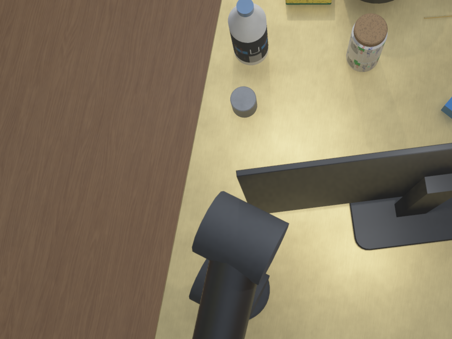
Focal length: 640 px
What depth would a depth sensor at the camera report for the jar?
roughly 1125 mm
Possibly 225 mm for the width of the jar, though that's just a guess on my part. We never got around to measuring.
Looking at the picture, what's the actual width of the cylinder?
roughly 49 mm
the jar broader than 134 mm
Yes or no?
no
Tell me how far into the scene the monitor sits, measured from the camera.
roughly 929 mm
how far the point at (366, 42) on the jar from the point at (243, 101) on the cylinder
roughly 254 mm
